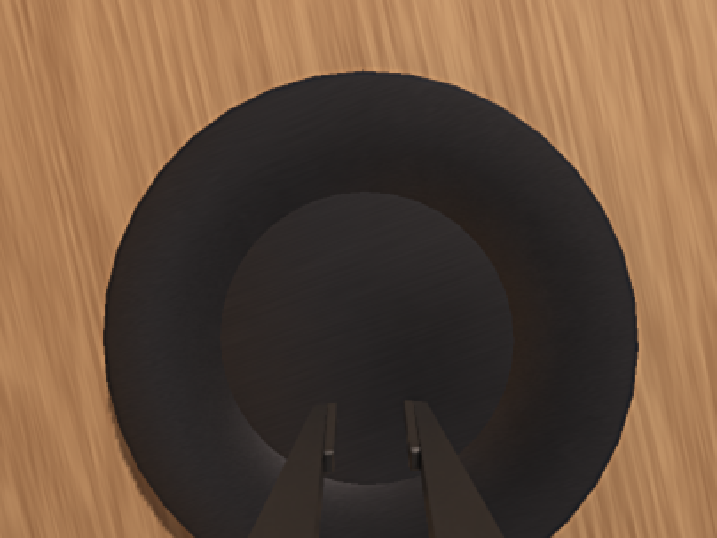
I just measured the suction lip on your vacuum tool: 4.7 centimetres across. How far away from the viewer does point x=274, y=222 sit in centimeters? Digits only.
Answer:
25.7
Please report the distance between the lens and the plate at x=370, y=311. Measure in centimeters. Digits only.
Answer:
25.5
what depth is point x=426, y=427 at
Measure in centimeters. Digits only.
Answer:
15.5
